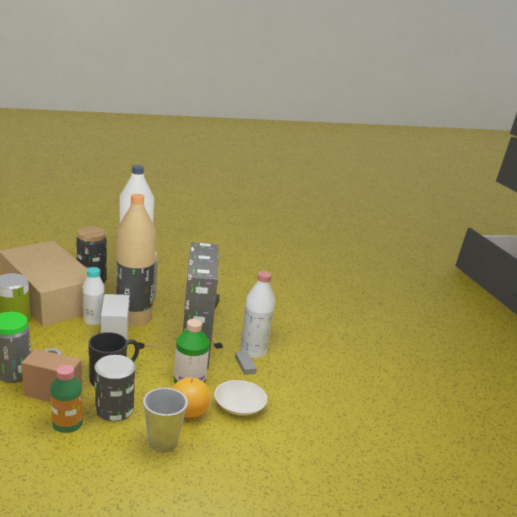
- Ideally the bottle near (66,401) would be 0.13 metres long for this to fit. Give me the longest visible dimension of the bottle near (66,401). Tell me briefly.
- Roughly 0.132 metres at its longest.
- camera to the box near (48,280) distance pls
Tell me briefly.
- I'd say 1.41 metres.
